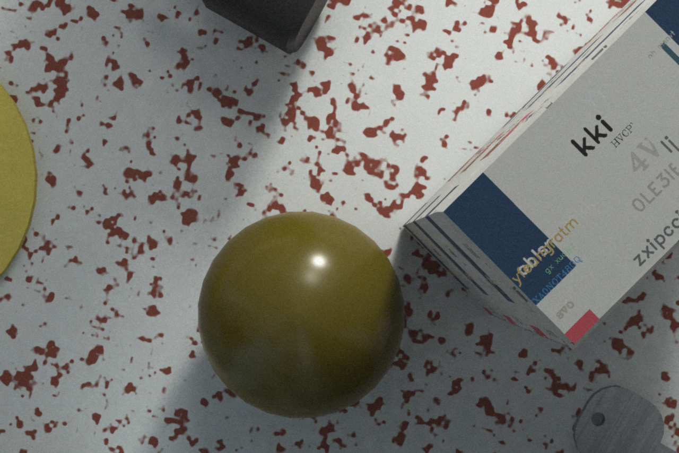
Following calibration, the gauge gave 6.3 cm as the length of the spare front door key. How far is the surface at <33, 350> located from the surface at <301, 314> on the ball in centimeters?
9.8 cm

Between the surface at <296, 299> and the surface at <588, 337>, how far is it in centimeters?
10.1 cm

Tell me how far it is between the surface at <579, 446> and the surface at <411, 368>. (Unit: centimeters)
5.3 cm

